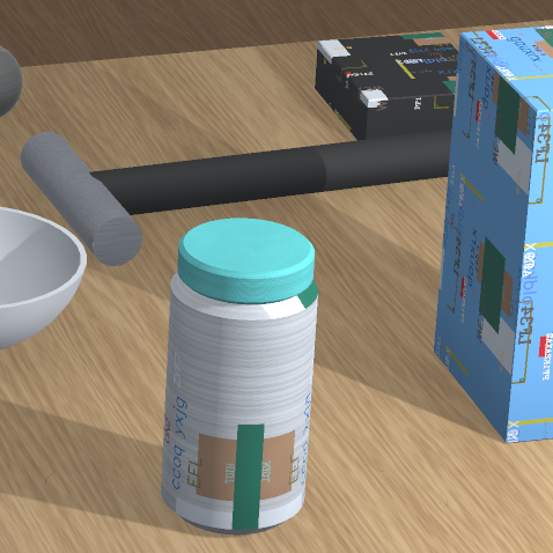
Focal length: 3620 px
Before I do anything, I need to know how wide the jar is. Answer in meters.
0.06

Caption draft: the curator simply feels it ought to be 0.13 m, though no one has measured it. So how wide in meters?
0.06

